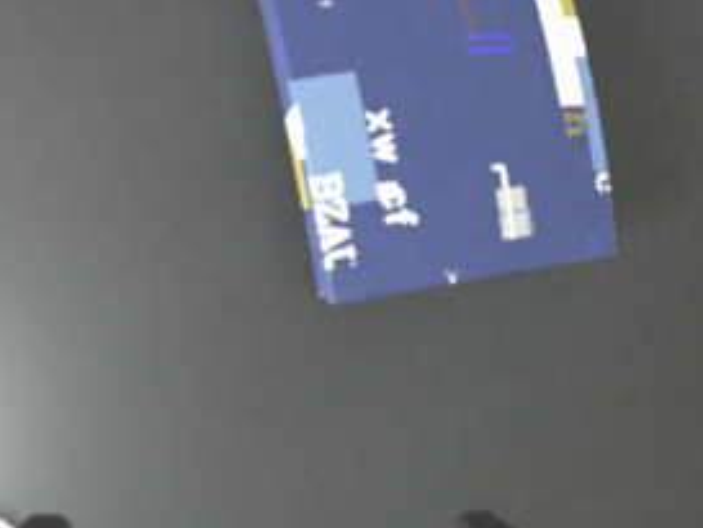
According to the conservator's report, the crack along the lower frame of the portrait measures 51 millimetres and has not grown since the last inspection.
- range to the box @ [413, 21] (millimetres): 168
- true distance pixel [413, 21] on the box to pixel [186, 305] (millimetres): 114
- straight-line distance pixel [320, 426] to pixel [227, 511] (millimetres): 46
